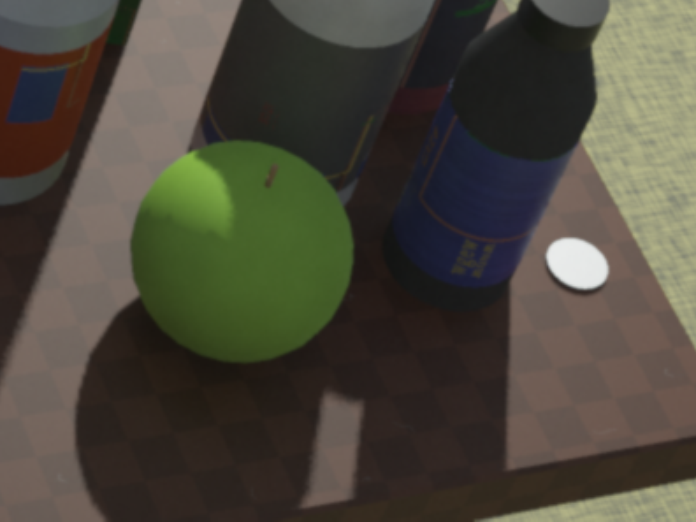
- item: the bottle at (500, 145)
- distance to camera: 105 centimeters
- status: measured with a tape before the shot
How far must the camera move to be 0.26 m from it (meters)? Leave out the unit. 0.79
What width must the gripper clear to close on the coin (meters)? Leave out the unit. 0.02
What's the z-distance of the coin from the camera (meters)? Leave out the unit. 1.13
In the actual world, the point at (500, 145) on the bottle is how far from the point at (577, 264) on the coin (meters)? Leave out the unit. 0.1
